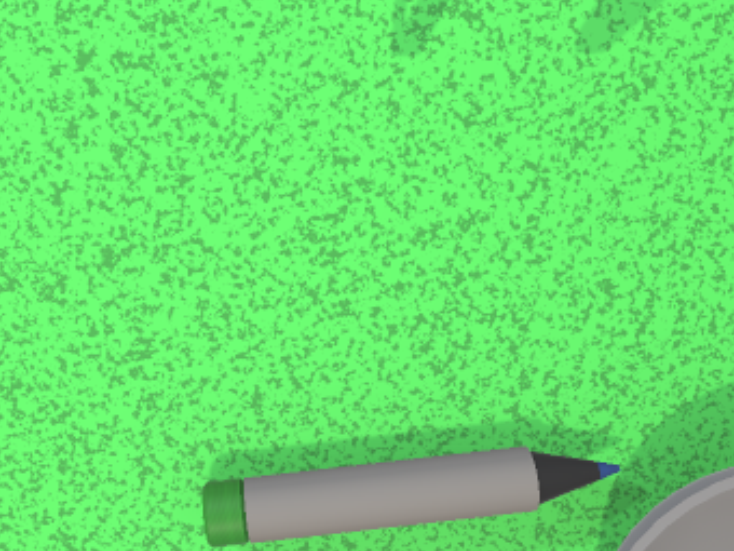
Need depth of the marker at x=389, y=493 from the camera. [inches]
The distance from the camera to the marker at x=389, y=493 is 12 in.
12 in, as you mentioned.
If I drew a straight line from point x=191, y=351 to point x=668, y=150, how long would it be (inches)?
I get 6.7 in.
